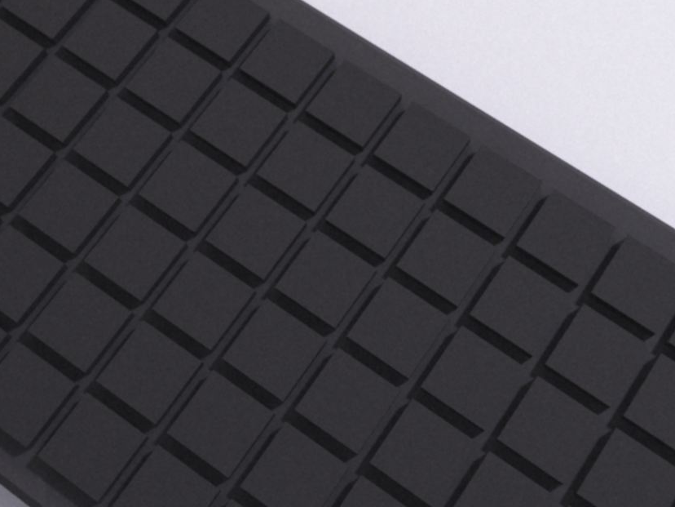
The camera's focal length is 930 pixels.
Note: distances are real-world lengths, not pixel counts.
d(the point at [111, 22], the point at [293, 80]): 5 centimeters
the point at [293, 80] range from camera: 22 centimeters
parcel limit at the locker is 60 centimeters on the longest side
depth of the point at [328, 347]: 20 centimeters
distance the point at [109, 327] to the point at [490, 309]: 8 centimeters
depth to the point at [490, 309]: 20 centimeters
